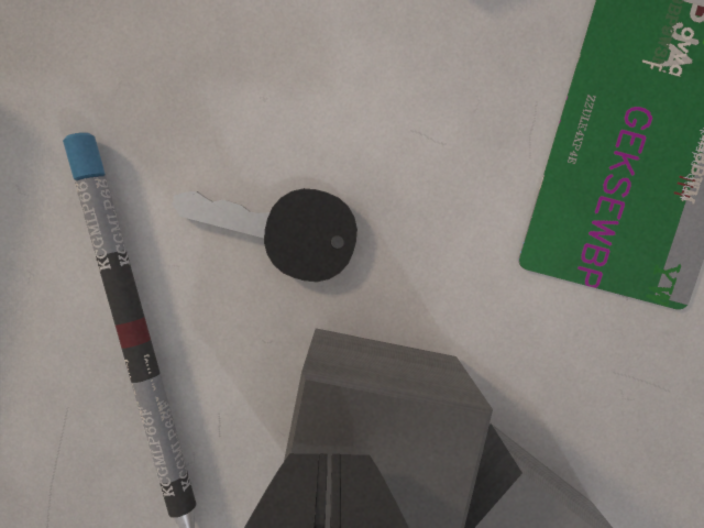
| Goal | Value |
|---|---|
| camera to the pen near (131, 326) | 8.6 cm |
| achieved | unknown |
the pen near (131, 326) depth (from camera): 15.1 cm.
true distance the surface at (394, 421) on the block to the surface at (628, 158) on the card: 10.5 cm.
